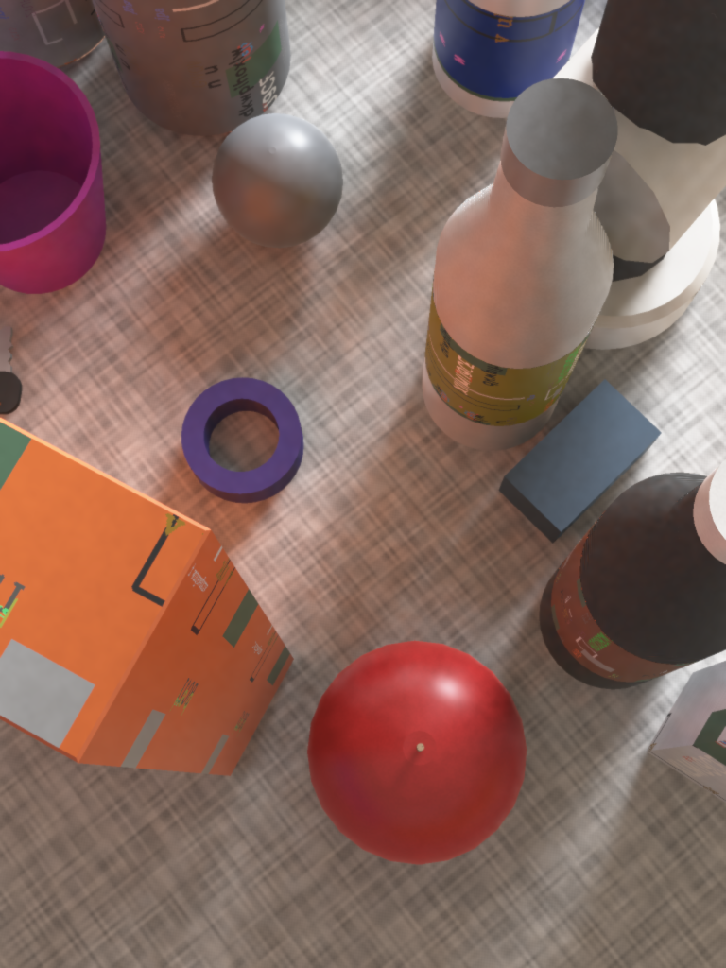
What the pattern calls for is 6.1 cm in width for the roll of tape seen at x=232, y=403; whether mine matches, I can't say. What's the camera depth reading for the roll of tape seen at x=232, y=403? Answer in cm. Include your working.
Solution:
Physical span ≈ 5.0 cm
Opposite edges: (184, 455), (299, 426)
Span in pixels = sqrt((299 - 184)^2 + (455 - 426)^2) = 119 px
Focal length ≈ 1320 px
Distance = focal length * physical span / span in pixels = 1320 * 5.0 / 119 = 55.5 cm
